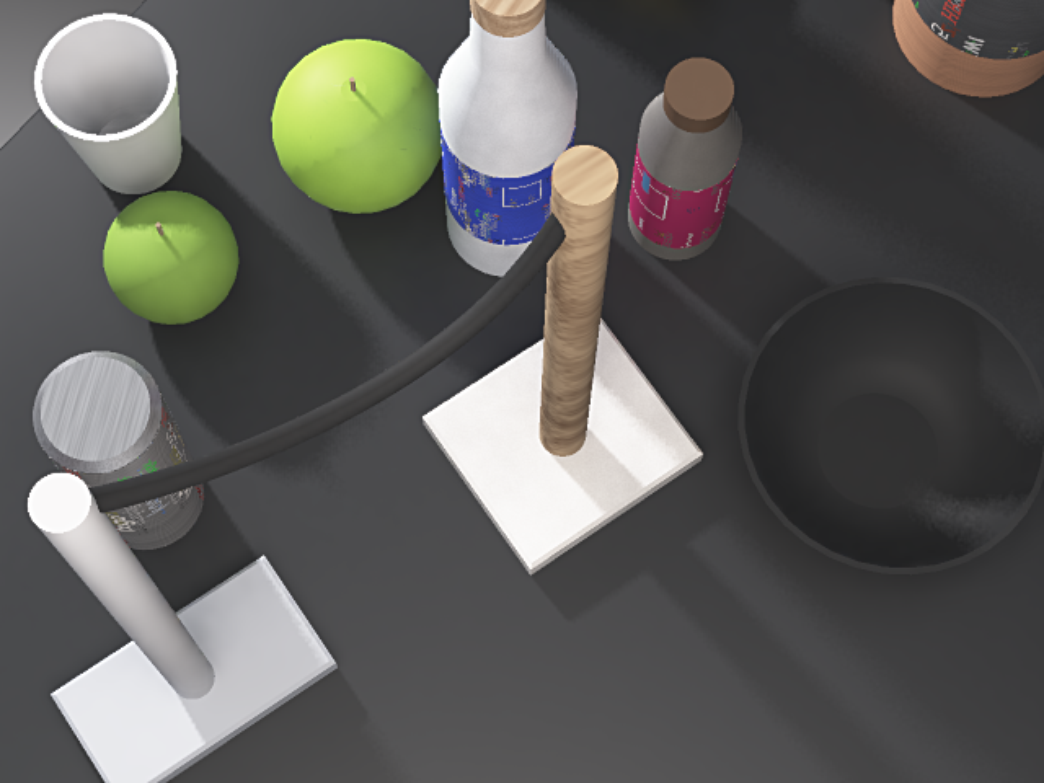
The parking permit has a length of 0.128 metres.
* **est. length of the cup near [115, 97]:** 0.089 metres
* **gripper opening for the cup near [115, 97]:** 0.063 metres
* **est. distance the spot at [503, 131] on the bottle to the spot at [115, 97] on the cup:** 0.247 metres
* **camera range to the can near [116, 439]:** 0.834 metres
